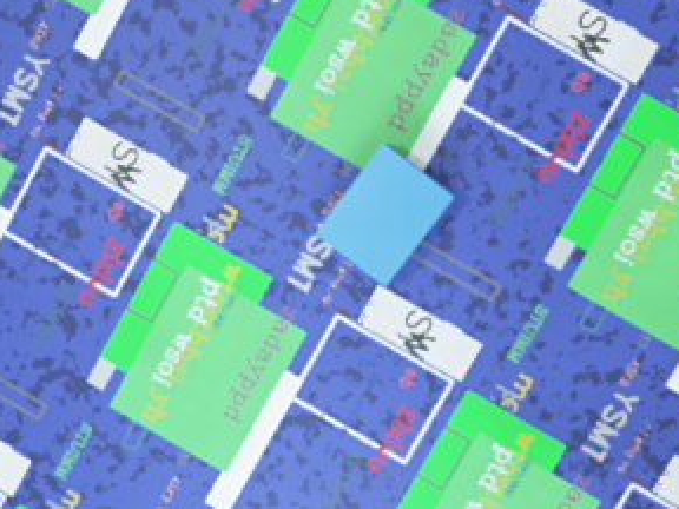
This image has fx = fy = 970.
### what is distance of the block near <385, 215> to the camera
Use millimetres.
418 mm

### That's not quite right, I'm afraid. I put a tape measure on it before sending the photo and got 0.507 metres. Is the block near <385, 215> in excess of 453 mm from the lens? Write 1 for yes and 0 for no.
1

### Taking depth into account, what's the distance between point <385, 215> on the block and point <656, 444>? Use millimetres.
201 mm

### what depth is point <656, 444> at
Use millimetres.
541 mm

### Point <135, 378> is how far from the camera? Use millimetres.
564 mm

